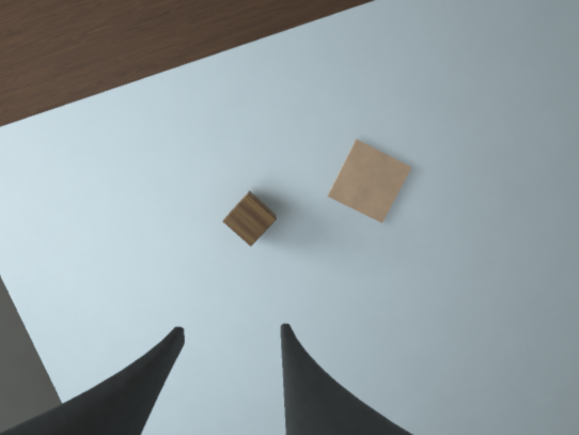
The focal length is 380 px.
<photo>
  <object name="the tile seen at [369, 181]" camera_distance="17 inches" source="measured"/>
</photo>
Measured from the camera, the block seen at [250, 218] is 16 inches away.
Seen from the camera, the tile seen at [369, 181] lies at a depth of 17 inches.
